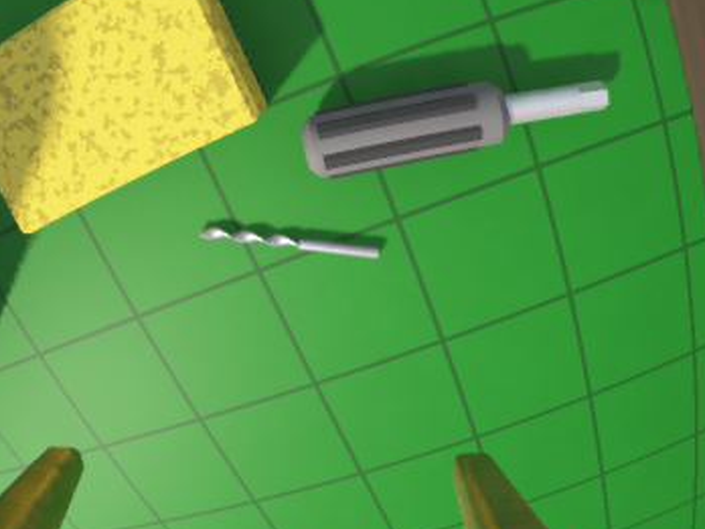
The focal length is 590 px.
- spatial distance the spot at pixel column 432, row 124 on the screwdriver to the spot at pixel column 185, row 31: 0.075 meters.
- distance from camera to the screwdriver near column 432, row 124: 0.167 meters.
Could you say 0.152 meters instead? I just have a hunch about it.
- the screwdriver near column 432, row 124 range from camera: 0.167 meters.
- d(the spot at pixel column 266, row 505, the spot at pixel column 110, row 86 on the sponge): 0.193 meters.
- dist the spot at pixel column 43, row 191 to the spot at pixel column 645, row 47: 0.203 meters.
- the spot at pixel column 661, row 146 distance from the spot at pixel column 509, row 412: 0.121 meters.
